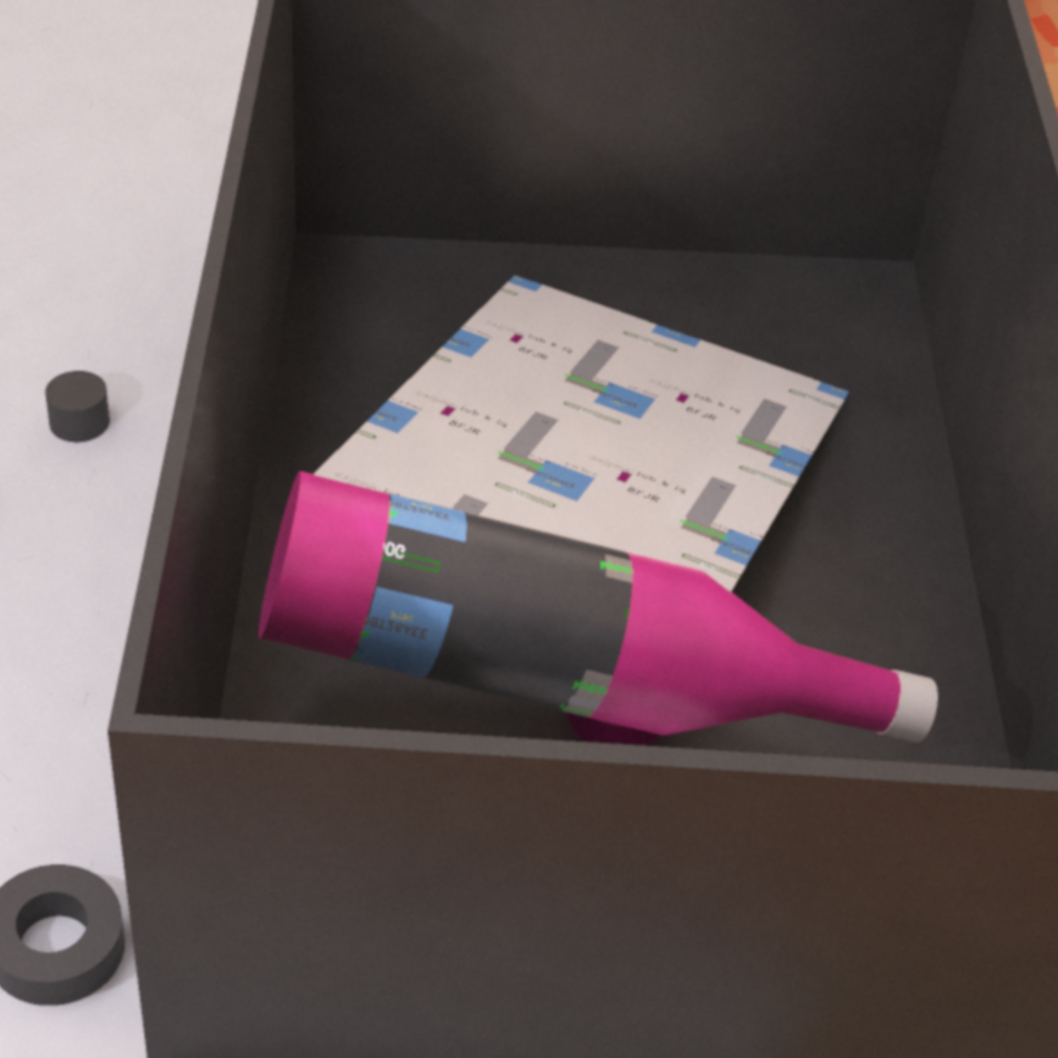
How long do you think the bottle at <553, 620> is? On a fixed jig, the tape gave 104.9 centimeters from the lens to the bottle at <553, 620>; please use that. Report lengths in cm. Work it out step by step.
Distance from the camera ≈ 104.9 cm (given)
Edges: (273, 553), (933, 712)
Apparent span = √((933 - 273)² + (712 - 553)²) = 679 px
Focal length ≈ 2070 px
Actual span = distance from the camera · apparent span / focal length = 104.9 · 679 / 2070 = 34.4 cm
